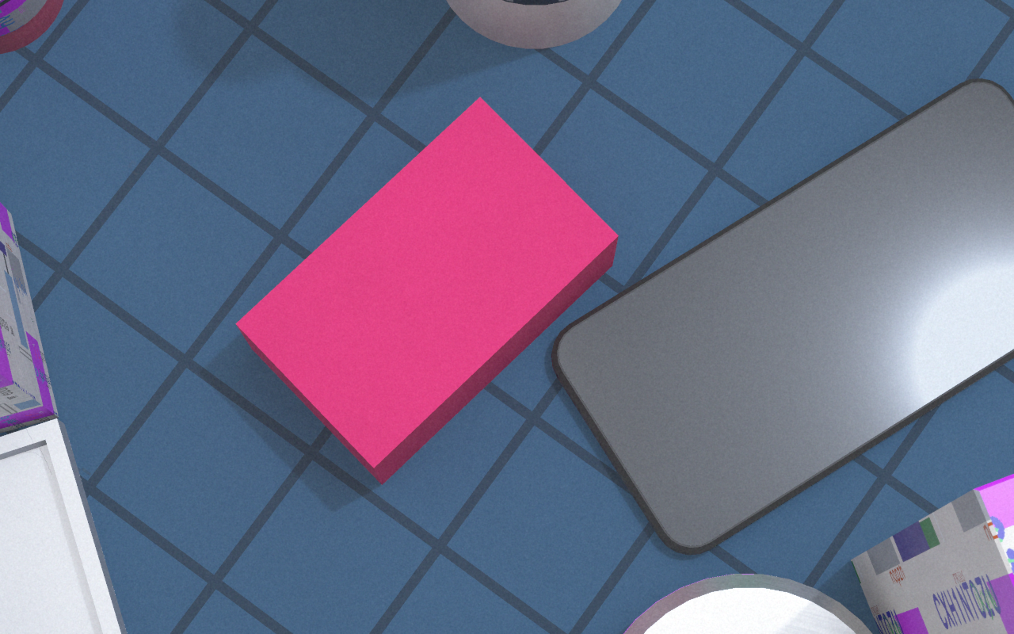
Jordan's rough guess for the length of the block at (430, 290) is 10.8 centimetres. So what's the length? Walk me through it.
Depth ≈ 61.8 cm
Opposite edges: (307, 406), (554, 171)
Apparent size = √((554 − 307)² + (406 − 171)²) = 341 px
Focal length ≈ 2290 px
Actual size = depth × apparent size ÷ focal length = 61.8 × 341 ÷ 2290 = 9.2 cm
